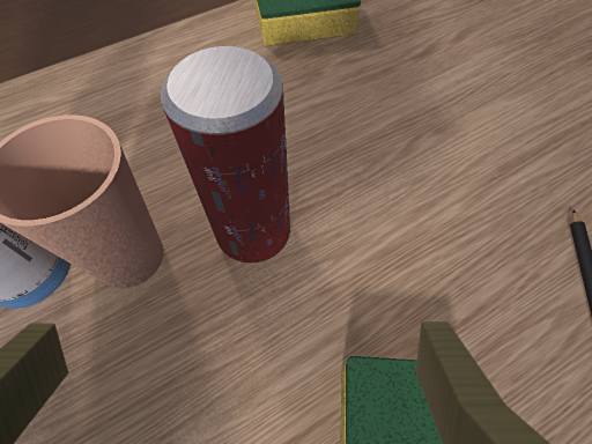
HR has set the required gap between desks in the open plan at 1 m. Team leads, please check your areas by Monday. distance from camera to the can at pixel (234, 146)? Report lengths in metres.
About 0.166 m.
